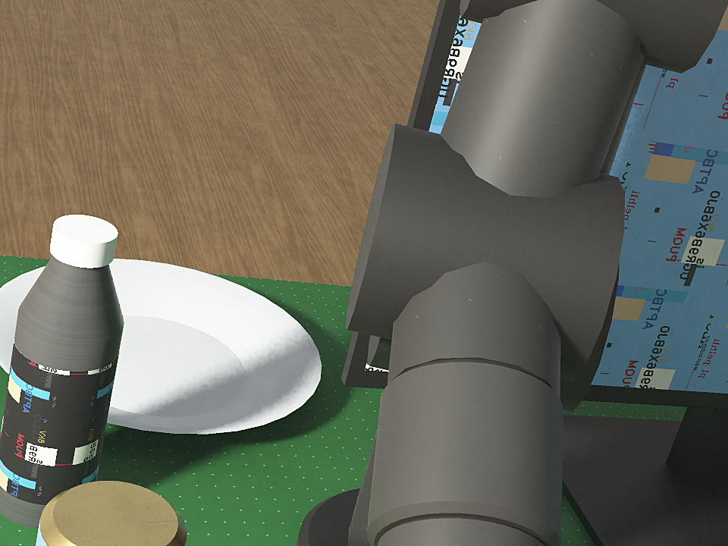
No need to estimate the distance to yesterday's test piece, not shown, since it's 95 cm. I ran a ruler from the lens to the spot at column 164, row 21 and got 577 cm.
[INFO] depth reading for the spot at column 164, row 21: 577 cm
